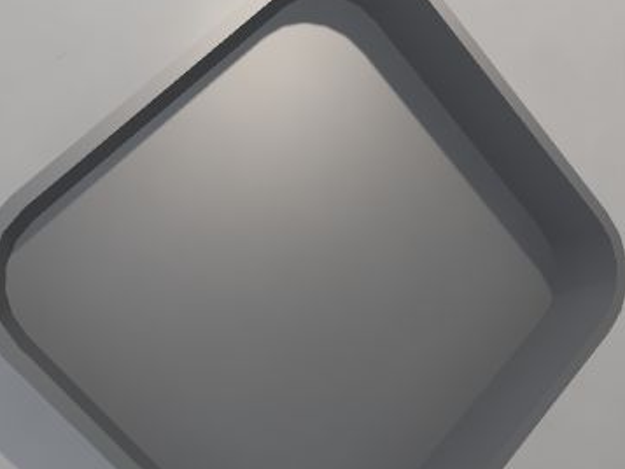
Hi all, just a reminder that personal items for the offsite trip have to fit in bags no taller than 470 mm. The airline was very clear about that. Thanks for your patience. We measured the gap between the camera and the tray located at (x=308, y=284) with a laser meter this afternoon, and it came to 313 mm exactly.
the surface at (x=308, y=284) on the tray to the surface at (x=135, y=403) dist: 119 mm
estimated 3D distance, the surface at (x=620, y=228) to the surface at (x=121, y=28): 364 mm
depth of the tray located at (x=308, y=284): 313 mm
